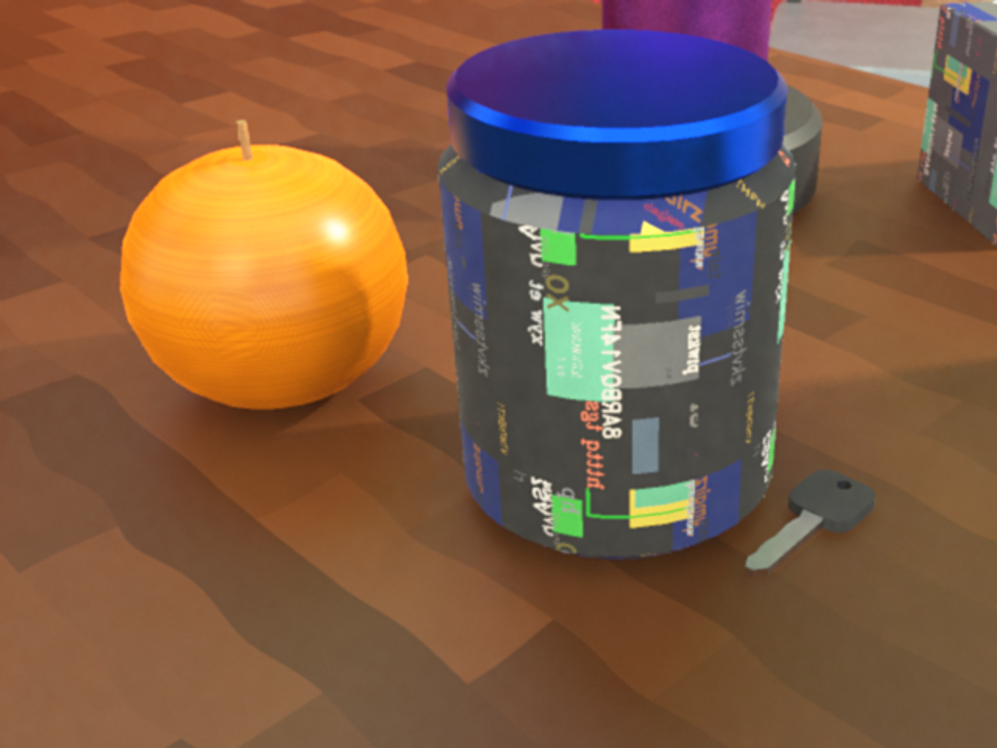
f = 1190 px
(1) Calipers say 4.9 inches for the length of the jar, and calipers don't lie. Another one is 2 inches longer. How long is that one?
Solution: 6.9 inches.
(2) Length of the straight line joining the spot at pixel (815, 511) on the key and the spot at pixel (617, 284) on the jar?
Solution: Around 3.6 inches.
